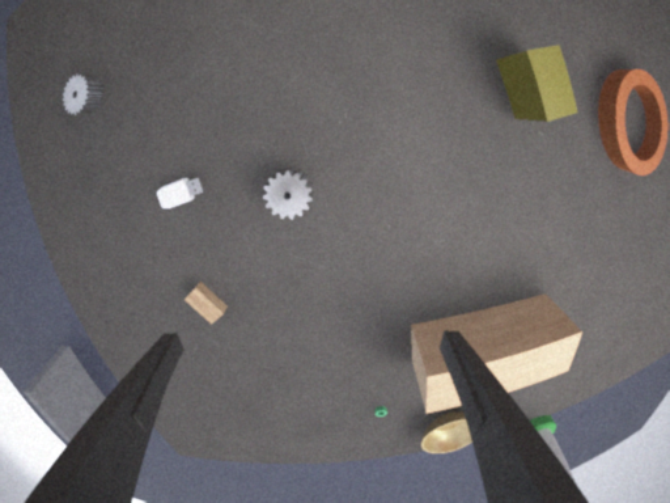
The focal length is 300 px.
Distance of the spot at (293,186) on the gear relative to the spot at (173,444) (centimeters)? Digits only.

48.2

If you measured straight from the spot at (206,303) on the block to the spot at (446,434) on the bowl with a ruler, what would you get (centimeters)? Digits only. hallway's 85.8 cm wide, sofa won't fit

35.1

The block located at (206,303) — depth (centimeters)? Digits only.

25.1

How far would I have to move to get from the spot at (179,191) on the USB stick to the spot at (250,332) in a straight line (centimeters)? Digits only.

14.6

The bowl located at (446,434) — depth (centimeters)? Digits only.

34.7

